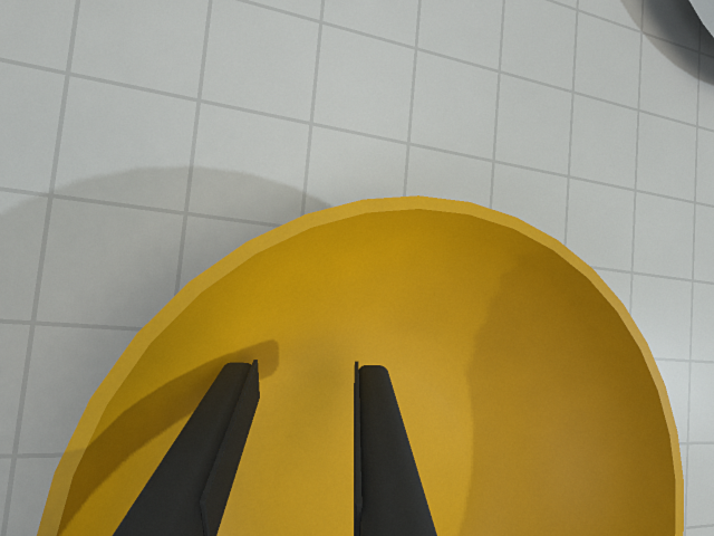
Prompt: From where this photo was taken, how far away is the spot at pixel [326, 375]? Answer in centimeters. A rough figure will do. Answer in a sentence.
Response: Seen from the camera, the spot at pixel [326, 375] lies at a depth of 13 centimetres.

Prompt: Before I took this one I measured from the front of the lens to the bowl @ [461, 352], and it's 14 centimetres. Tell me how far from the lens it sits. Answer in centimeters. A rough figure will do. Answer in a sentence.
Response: Along the camera's viewing axis, the bowl @ [461, 352] is 14 centimetres out.

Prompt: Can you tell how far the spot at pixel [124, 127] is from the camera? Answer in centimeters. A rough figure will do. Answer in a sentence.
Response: The depth of the spot at pixel [124, 127] is 12 centimetres.

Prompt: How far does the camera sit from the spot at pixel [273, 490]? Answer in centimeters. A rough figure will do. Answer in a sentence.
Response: The camera sees the spot at pixel [273, 490] at a depth of 12 centimetres.

